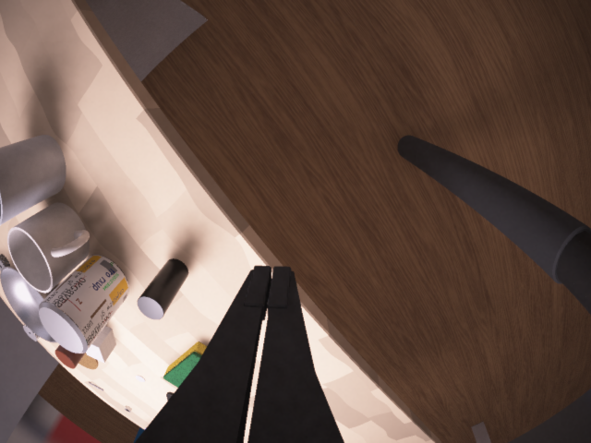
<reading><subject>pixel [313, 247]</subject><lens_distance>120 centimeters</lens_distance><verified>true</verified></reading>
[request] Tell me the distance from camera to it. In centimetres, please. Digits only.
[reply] 120
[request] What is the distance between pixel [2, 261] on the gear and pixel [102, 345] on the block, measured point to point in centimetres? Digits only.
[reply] 27.6
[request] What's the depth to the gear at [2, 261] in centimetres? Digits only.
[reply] 33.4
